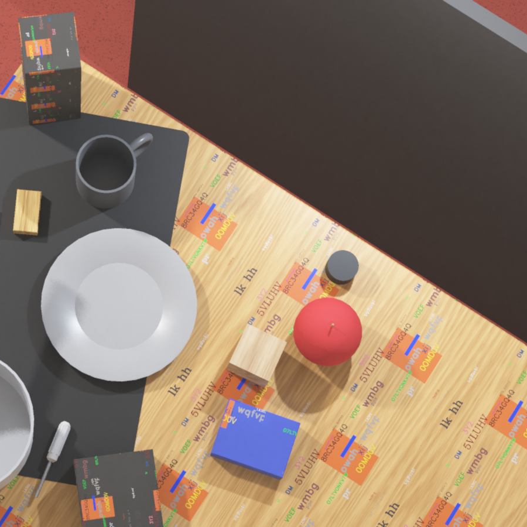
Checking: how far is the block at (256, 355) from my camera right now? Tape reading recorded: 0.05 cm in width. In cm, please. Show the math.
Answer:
0.05 cm can't be right, so I'll go by the picture.
Real size ~ 5.3 cm
Endpoints: (236, 346), (276, 365)
Size in the image = sqrt((276 - 236)**2 + (365 - 346)**2) = 44 px
Focal length ~ 1890 px
Depth = focal length * real size / size in the image = 1890 * 5.3 / 44 = 227.7 cm
